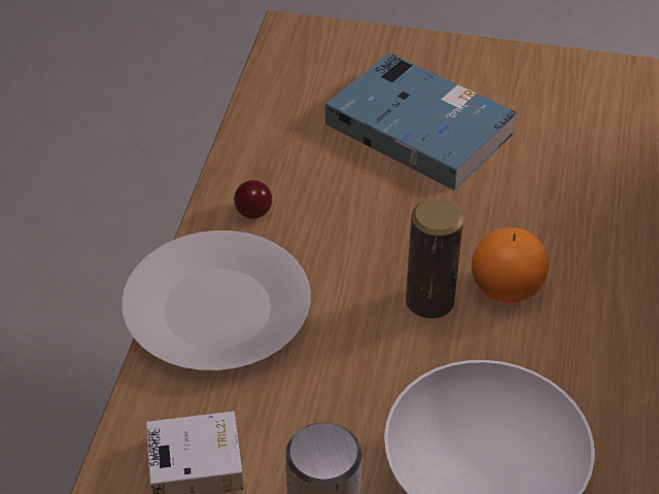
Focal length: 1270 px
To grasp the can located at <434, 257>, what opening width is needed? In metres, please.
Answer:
Roughly 0.05 metres
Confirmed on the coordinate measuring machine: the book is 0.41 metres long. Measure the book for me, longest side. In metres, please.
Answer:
0.41 metres
